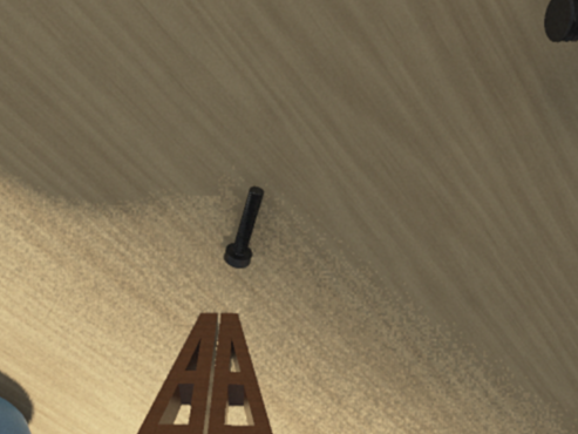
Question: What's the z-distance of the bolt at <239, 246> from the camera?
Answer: 159 millimetres

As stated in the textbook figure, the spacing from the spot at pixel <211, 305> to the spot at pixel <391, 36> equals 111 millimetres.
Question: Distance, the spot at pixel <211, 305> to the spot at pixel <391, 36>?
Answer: 111 millimetres

